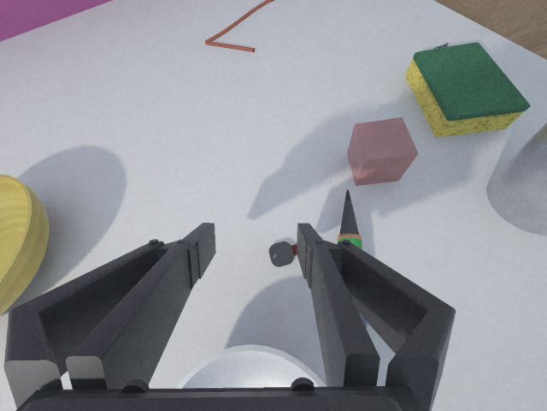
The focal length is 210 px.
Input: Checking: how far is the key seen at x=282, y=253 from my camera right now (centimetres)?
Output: 17.6 centimeters
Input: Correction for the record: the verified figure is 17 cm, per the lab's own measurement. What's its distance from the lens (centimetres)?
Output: 17 centimeters
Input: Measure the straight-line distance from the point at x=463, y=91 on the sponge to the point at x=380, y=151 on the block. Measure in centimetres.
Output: 11 centimeters
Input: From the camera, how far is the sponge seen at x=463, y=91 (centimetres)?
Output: 18.6 centimeters
